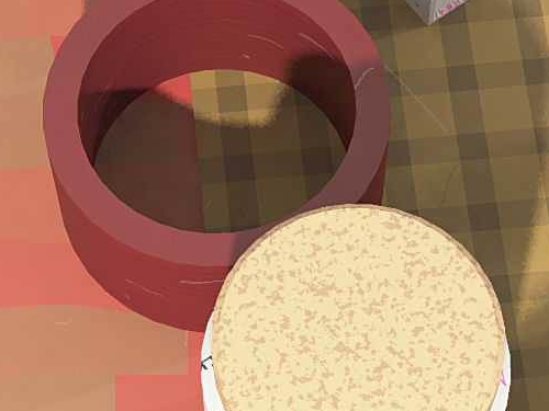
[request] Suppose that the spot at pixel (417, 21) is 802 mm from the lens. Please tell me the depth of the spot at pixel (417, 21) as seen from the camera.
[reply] 802 mm
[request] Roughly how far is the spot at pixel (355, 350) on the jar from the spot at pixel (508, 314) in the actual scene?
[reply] about 157 mm
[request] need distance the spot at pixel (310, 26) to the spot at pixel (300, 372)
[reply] about 176 mm
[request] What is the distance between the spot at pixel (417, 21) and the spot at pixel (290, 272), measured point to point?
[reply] about 212 mm
